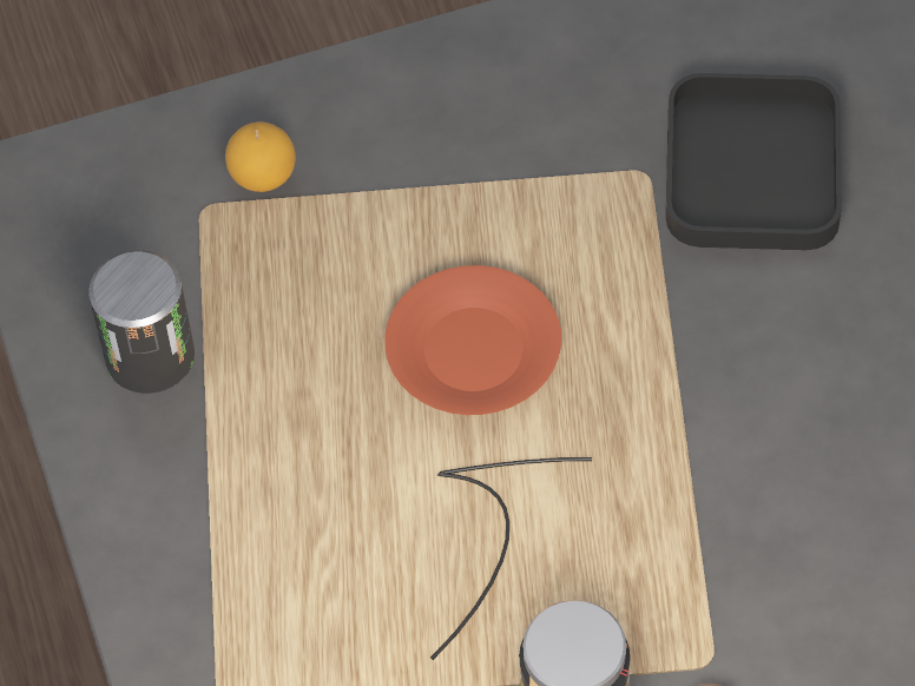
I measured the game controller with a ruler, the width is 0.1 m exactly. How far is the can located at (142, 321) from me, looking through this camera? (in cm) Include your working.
Physical size ~ 7.1 cm
Edges: (98, 330), (186, 313)
Size in the image = sqrt((186 - 98)**2 + (330 - 313)**2) = 90 px
Focal length ~ 3080 px
Distance from the camera = focal length * physical size / size in the image = 3080 * 7.1 / 90 = 243.0 cm
